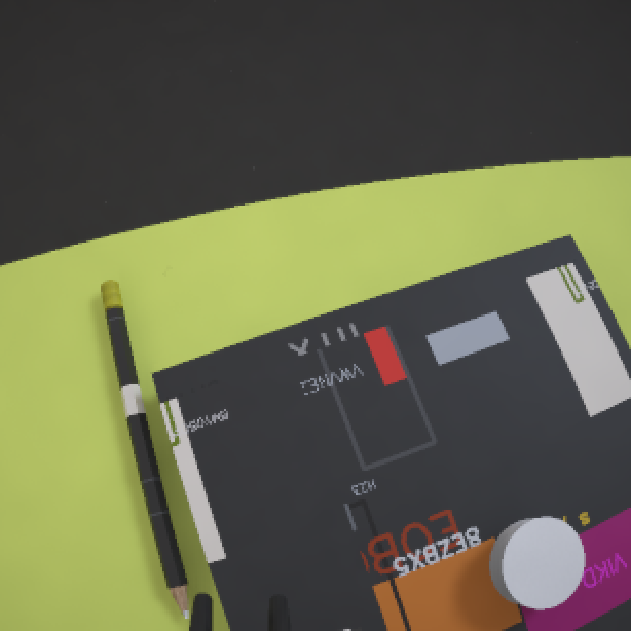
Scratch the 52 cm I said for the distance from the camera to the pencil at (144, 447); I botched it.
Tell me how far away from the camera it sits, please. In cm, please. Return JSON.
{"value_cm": 17}

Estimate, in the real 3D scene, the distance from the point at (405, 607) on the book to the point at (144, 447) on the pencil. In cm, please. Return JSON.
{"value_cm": 10}

